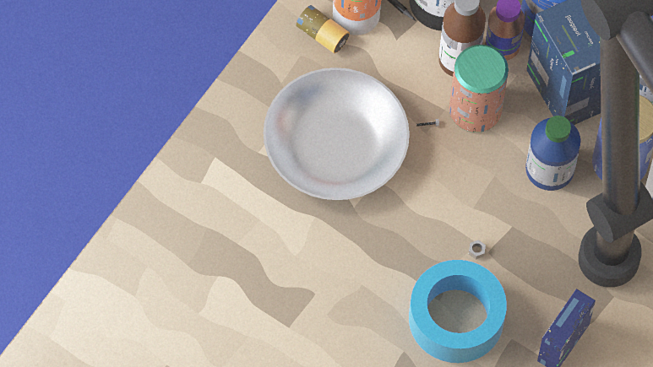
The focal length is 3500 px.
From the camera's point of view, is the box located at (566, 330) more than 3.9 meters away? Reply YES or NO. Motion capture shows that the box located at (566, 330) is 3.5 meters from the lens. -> NO
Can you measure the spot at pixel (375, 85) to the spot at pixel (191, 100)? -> 0.9 meters
